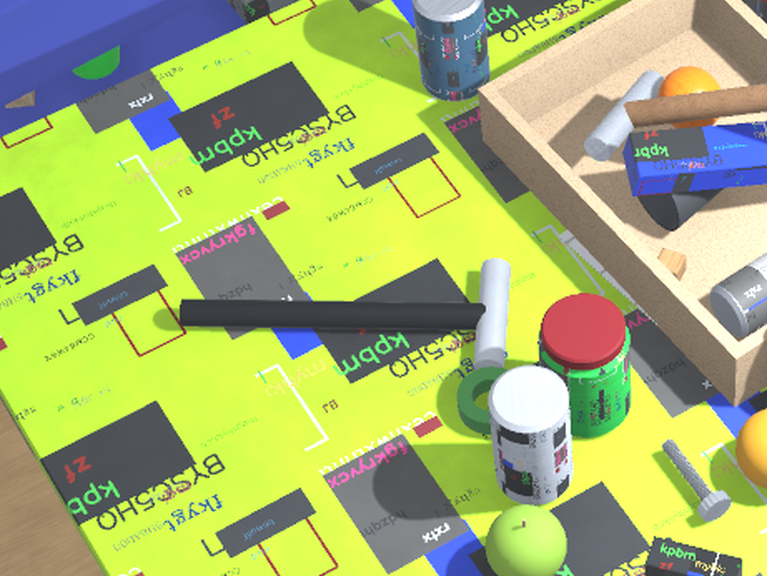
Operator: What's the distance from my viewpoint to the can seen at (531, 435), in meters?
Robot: 2.05 m
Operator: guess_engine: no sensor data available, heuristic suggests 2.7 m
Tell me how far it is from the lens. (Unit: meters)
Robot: 2.05 m
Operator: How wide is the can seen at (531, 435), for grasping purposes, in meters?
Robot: 0.06 m
